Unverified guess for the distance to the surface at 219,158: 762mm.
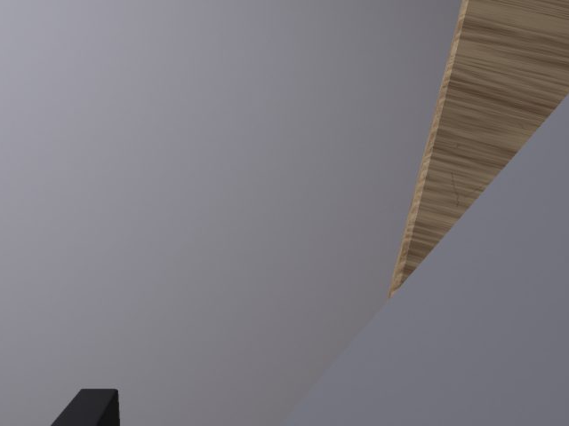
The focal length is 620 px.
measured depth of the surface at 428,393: 183mm
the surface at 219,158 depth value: 1268mm
